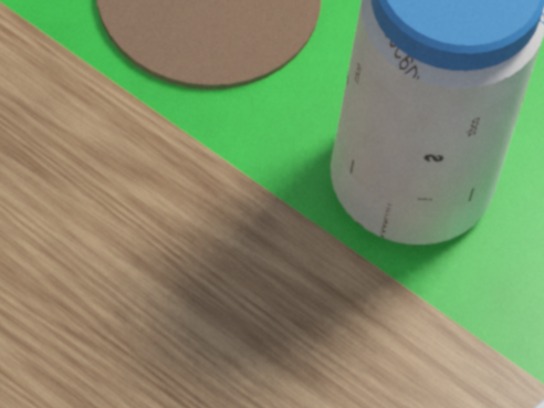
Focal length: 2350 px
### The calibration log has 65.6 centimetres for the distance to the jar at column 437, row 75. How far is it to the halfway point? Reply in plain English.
That comes to 32.8 centimetres.

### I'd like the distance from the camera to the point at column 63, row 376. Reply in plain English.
That's 70.7 centimetres.

